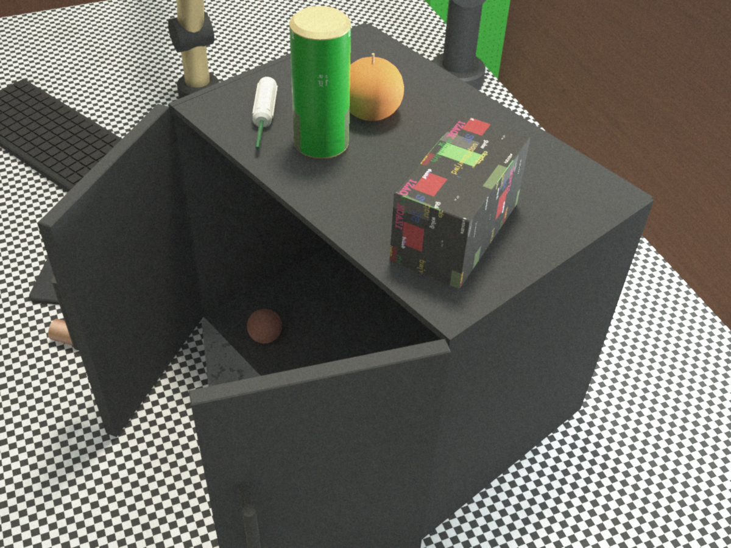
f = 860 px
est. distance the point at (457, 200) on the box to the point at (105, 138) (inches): 33
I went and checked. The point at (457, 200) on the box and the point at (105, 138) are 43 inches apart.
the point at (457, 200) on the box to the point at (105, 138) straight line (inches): 43
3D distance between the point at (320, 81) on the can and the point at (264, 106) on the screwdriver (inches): 6
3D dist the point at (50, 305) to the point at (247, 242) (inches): 14
